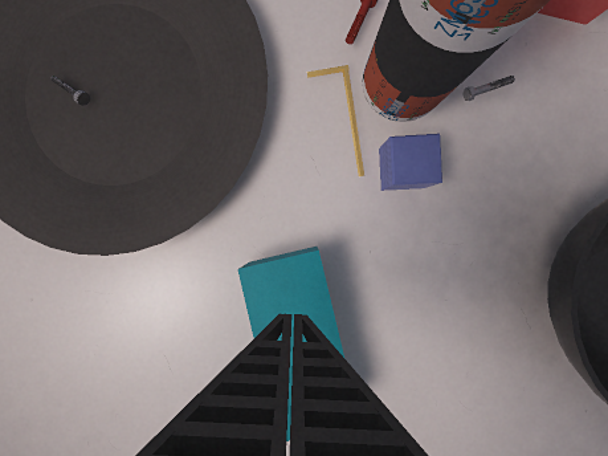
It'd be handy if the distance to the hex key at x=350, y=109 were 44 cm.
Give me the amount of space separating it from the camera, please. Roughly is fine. 19 cm
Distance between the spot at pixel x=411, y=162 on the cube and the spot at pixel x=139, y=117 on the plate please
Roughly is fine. 18 cm
